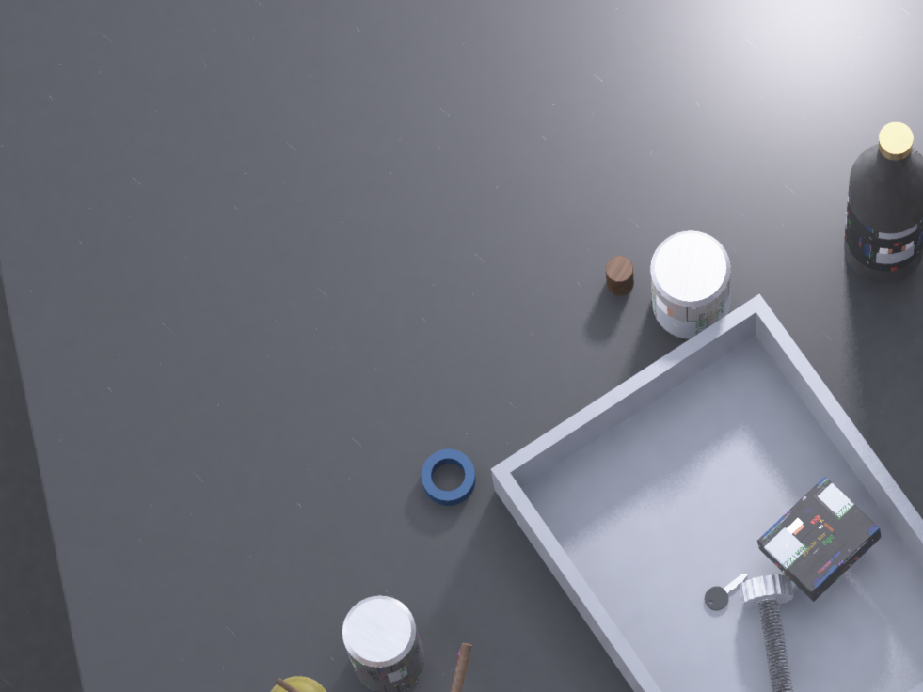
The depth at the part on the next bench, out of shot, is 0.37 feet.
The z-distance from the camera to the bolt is 12.7 feet.
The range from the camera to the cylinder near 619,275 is 12.9 feet.
